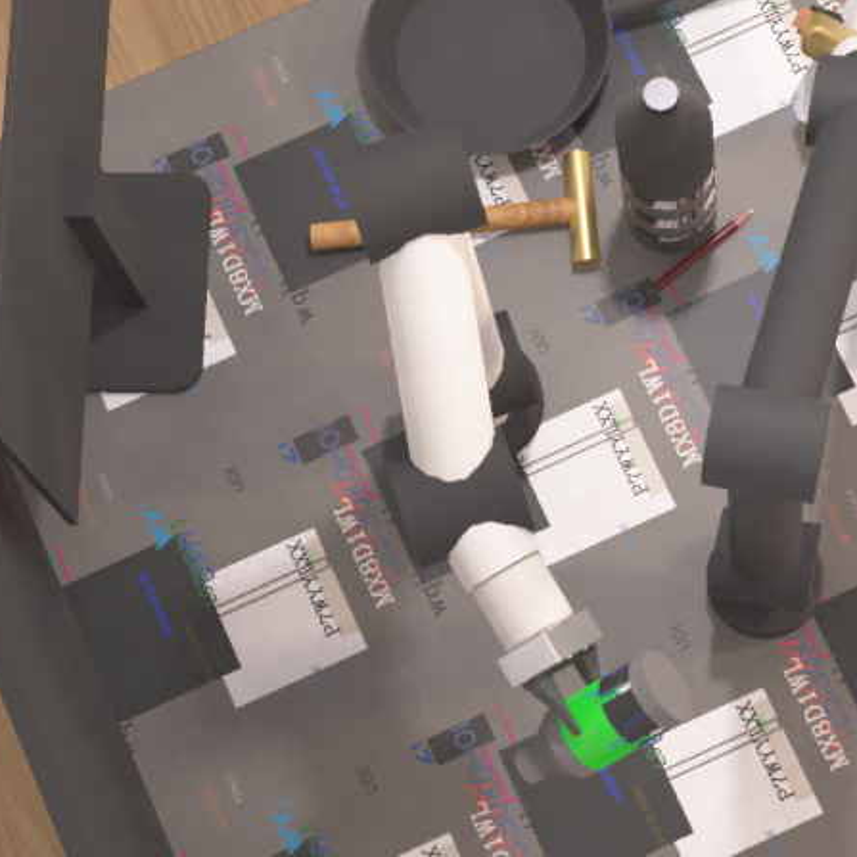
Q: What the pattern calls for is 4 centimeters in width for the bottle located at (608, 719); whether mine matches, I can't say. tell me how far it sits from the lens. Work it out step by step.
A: True span ≈ 6.4 cm
Edge pixels: (580, 690), (619, 758)
Span in pixels = √((619 - 580)² + (758 - 690)²) = 78 px
Focal length ≈ 3210 px
Depth = focal length × true span / span in pixels = 3210 × 6.4 / 78 = 263.4 cm
